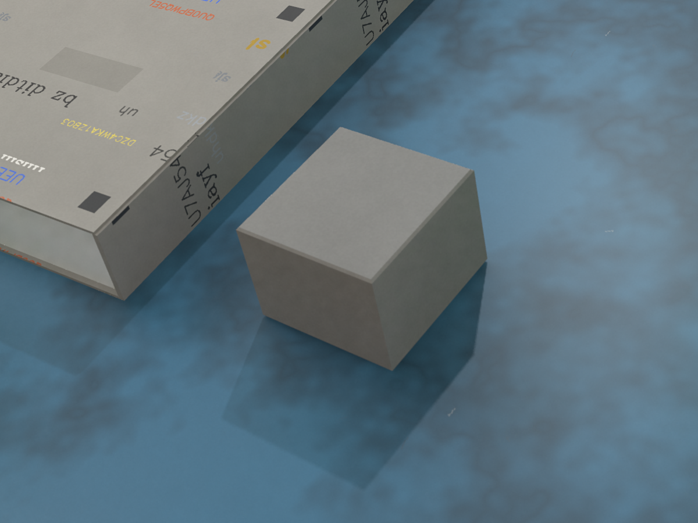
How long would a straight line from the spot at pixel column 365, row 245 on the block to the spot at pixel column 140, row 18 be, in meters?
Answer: 0.155 m
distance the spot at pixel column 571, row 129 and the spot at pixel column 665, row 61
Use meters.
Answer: 0.043 m
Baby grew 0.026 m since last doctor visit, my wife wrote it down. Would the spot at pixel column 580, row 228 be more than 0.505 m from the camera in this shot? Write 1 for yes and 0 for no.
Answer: 0
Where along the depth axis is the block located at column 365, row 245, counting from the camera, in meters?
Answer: 0.349 m
